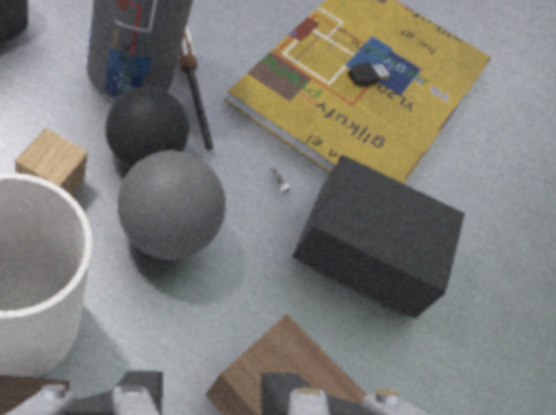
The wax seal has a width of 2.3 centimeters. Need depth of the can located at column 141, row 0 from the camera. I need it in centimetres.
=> about 39.5 cm
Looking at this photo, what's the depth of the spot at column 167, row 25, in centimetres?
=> about 41.9 cm
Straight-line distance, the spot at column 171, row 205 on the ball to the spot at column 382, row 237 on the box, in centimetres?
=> about 13.9 cm
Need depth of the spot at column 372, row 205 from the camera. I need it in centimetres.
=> about 44.1 cm
